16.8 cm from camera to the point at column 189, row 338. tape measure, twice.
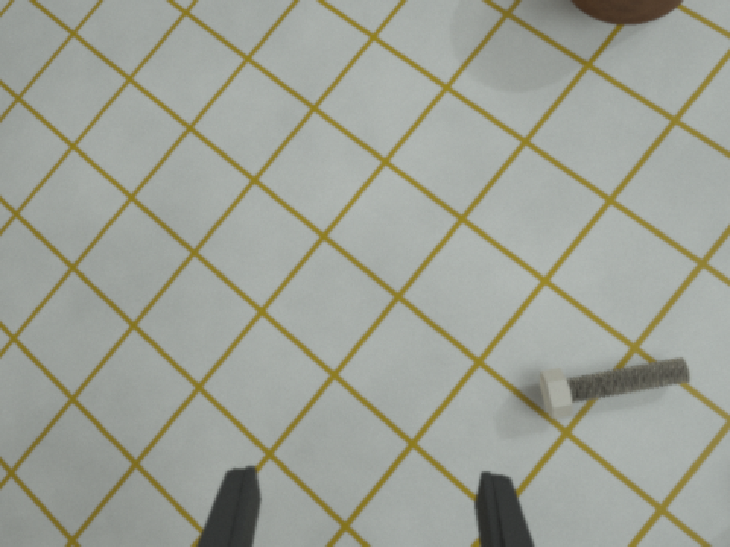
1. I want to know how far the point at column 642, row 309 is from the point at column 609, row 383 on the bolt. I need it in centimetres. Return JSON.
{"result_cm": 2.2}
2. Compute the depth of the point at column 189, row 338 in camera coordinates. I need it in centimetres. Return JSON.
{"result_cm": 16.8}
